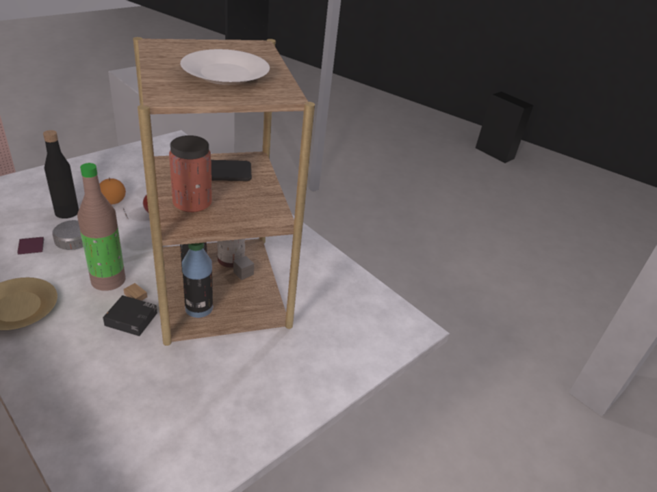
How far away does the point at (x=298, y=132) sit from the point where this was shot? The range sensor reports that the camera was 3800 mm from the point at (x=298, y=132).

3800 mm

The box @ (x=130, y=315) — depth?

approximately 1184 mm

